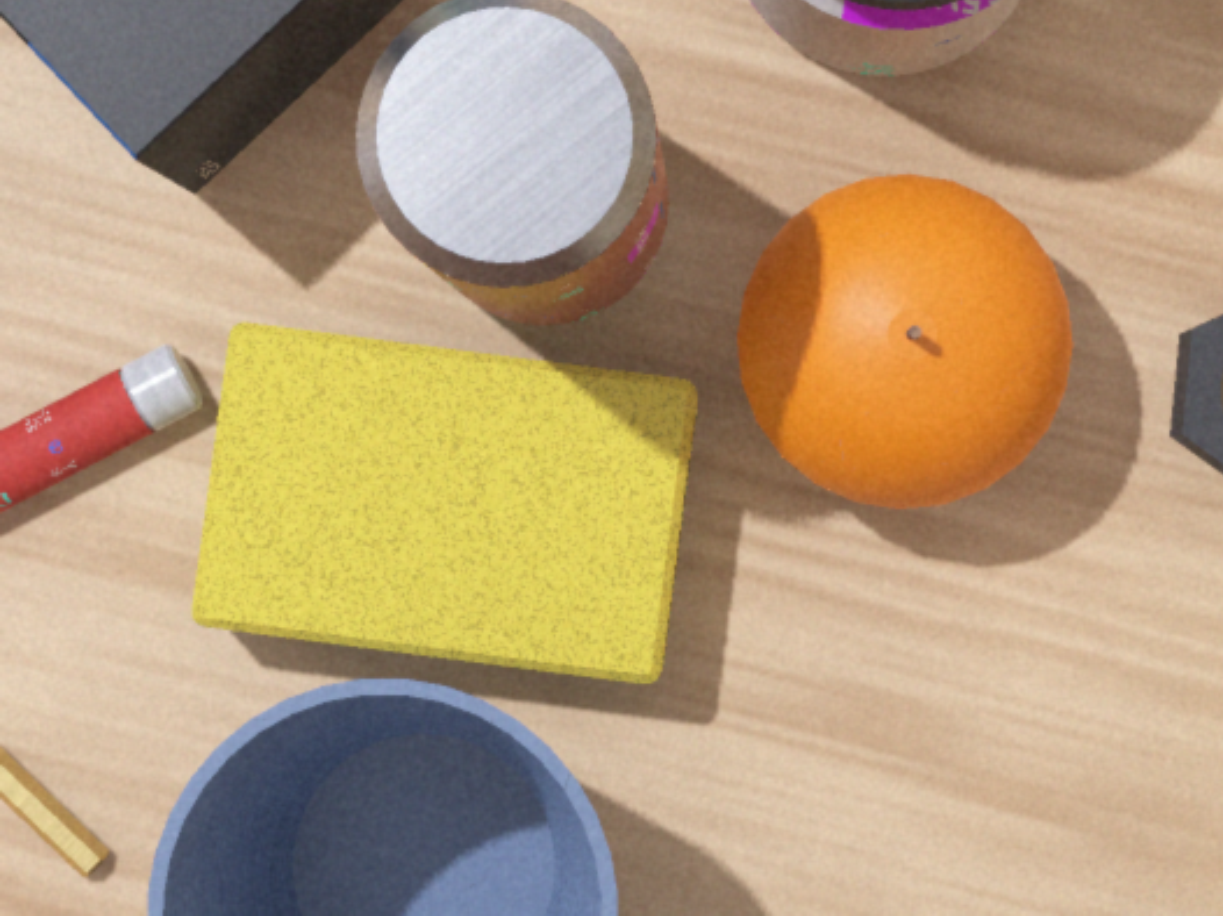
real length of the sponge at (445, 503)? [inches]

3.8

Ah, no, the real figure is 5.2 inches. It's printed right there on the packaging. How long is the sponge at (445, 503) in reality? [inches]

5.2

